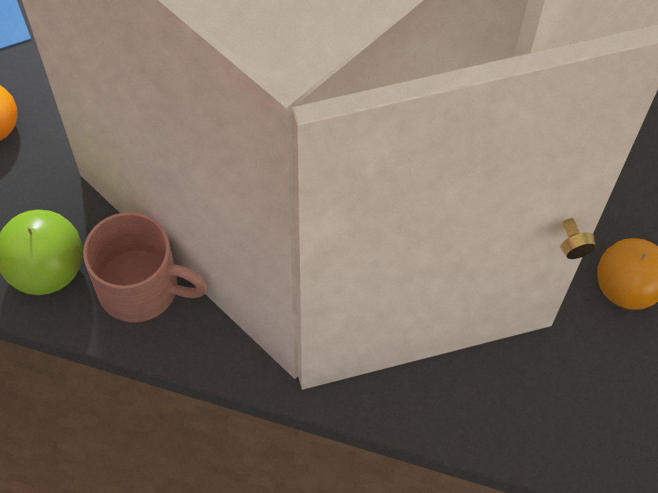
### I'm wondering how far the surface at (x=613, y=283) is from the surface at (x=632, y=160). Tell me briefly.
That's roughly 179 mm.

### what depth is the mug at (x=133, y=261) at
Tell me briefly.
I'd say 1165 mm.

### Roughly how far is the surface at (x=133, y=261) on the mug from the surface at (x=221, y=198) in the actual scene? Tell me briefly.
approx 274 mm

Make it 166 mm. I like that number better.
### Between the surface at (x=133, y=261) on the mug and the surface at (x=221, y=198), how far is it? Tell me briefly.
It comes to 274 mm.

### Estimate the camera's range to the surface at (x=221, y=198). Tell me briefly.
The depth is 921 mm.

